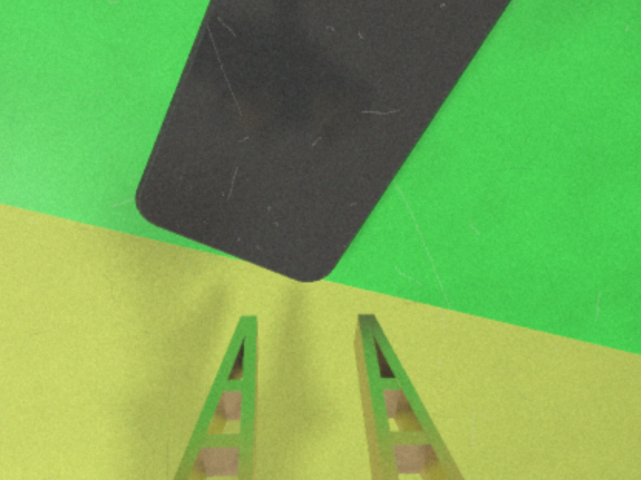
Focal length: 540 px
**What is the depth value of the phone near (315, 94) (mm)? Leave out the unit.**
165

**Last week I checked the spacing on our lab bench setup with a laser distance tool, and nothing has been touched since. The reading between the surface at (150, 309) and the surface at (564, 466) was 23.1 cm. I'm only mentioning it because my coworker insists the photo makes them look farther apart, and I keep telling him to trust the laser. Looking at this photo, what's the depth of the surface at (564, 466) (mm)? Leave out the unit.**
297

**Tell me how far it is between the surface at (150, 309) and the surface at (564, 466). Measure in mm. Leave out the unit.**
231

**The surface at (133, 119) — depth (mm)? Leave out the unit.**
177

